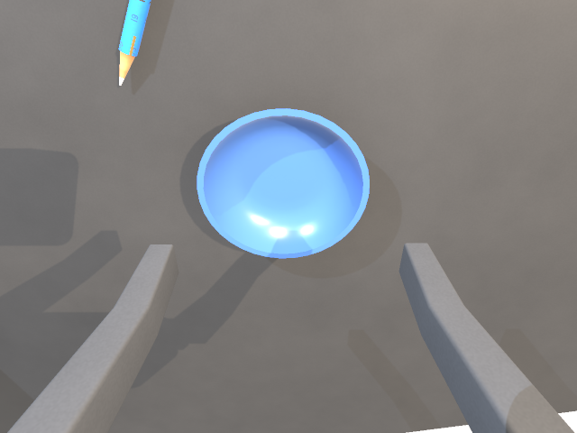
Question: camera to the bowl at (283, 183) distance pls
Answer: That's 20.6 cm.

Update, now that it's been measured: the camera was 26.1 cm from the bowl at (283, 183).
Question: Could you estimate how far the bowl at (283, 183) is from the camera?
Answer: That's 26.1 cm.

